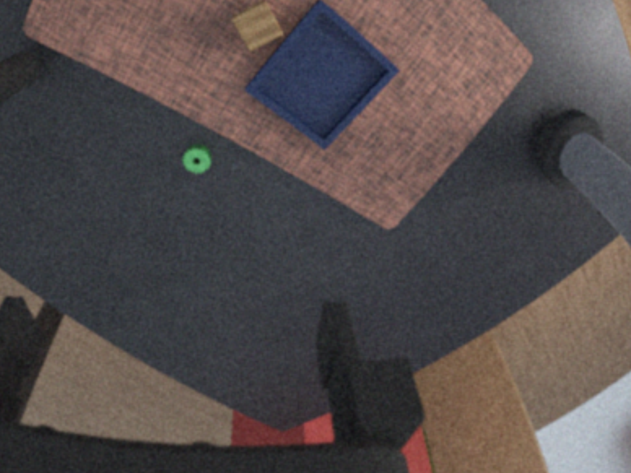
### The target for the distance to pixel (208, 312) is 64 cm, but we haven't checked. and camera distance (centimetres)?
Estimated at 48.5 cm.

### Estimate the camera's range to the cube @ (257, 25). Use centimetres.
Depth: 26.5 cm.

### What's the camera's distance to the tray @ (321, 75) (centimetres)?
Around 32 cm.

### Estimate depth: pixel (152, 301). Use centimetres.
Somewhere near 46.5 cm.

